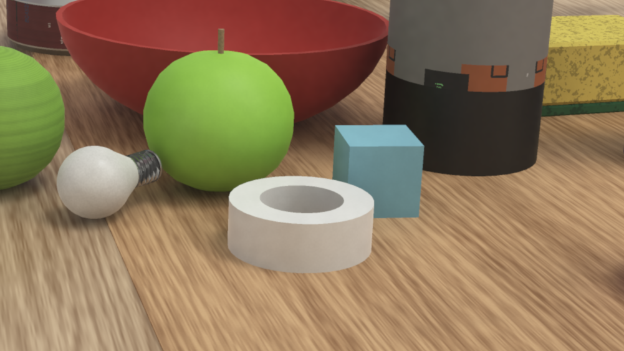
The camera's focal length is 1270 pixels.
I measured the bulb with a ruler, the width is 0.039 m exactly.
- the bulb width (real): 0.039 m
